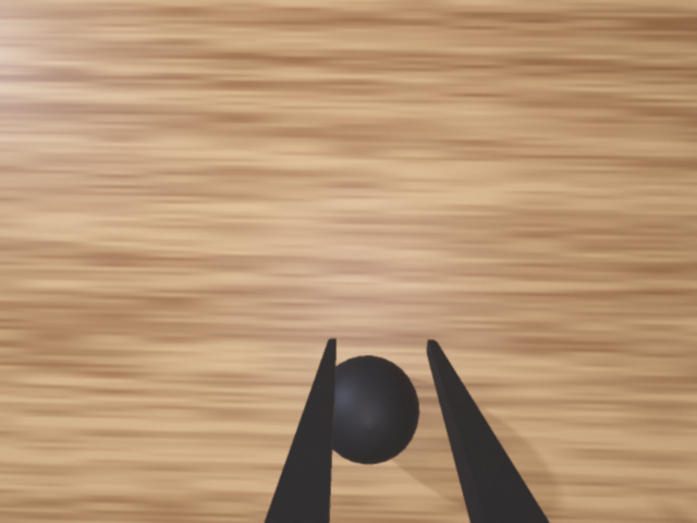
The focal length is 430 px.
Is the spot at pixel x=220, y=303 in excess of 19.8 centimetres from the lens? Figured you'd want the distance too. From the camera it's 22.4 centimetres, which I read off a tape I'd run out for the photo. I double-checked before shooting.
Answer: Yes.
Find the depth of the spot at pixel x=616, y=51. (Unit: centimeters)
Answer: 22.4 centimetres from the camera.
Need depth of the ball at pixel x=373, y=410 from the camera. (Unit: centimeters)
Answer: 17.5 centimetres.
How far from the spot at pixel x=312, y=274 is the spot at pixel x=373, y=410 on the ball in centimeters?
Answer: I get 7.9 centimetres.
